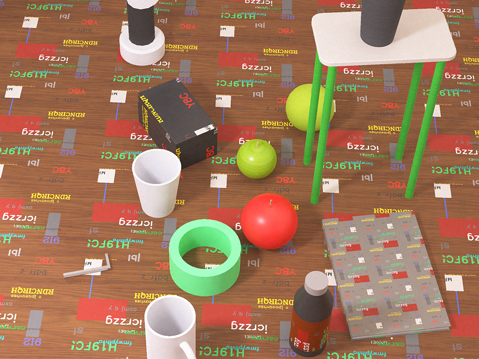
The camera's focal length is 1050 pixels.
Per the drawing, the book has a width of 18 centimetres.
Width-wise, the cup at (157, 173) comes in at 8 centimetres.
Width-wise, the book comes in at 18 centimetres.
